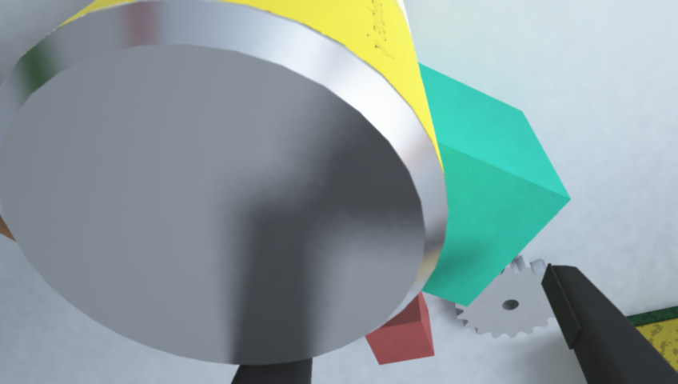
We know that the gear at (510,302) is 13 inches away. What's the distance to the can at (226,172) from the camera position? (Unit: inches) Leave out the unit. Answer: 3.7
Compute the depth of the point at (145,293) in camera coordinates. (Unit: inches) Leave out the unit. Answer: 4.6
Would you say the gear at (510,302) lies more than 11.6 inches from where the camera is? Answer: yes
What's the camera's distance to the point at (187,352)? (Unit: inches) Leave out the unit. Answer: 5.1
